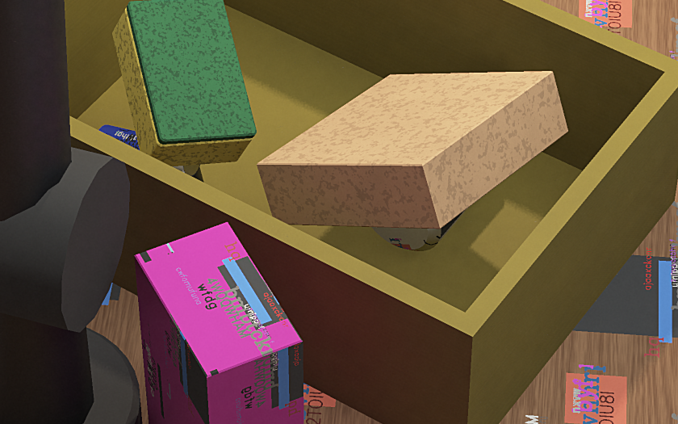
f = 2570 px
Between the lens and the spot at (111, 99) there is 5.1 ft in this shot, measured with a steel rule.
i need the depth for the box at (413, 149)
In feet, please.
4.4 ft
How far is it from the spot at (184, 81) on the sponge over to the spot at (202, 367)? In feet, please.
0.8 ft
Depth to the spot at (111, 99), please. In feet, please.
5.1 ft
